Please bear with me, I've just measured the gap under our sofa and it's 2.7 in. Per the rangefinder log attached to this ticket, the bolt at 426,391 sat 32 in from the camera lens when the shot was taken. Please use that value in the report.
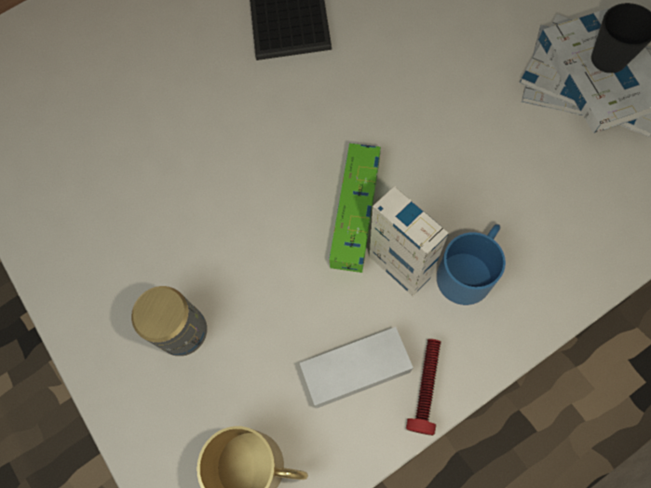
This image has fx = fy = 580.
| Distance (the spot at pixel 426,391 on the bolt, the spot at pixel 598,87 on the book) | 22 in |
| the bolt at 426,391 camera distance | 32 in |
